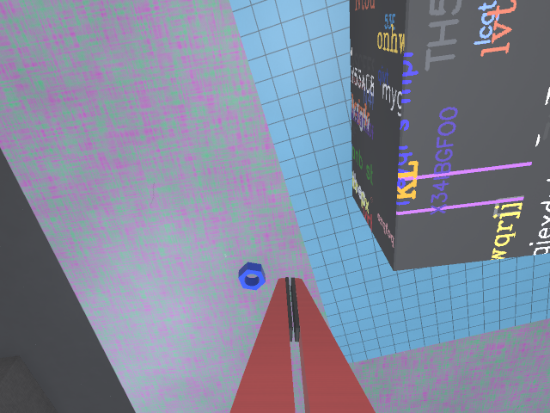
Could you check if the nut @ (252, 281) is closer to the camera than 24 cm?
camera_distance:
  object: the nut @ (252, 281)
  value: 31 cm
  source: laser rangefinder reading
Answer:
No
